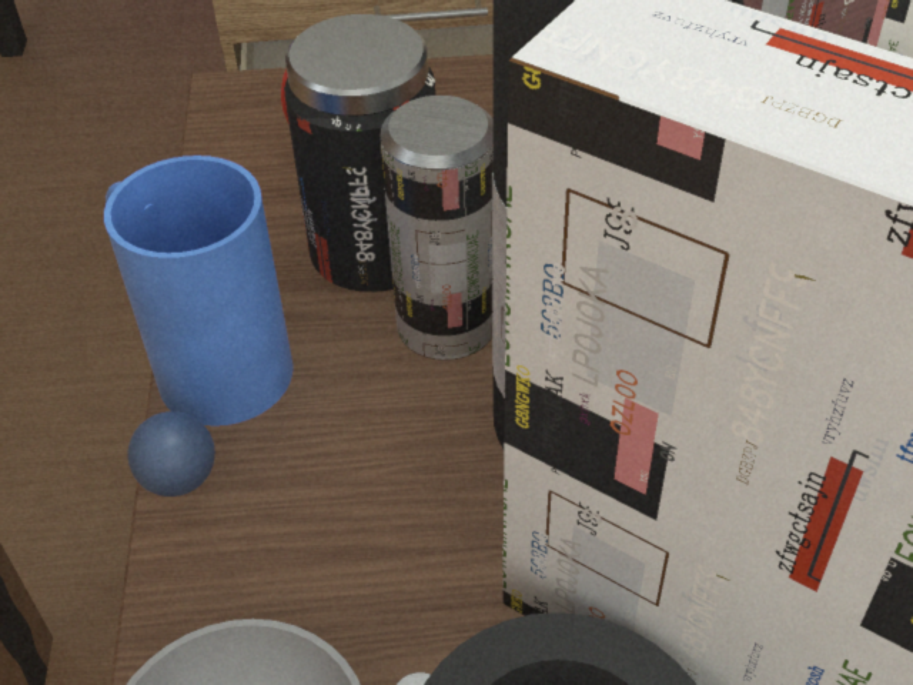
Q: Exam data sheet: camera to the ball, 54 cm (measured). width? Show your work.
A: Depth = 54.0 cm (as stated)
Edge pixels: (129, 453), (214, 453)
Size in pixels = 214 − 129 = 85 px
Focal length ≈ 1170 px
Actual size = depth × size in pixels / focal length = 54.0 × 85 / 1170 = 3.9 cm
